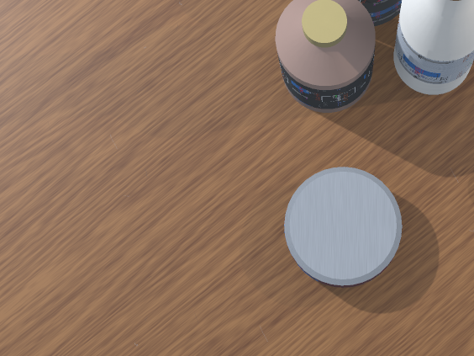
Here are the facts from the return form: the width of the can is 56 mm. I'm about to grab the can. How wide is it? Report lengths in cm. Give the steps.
Actual span ≈ 5.6 cm (as stated)
Answer: 5.6 cm
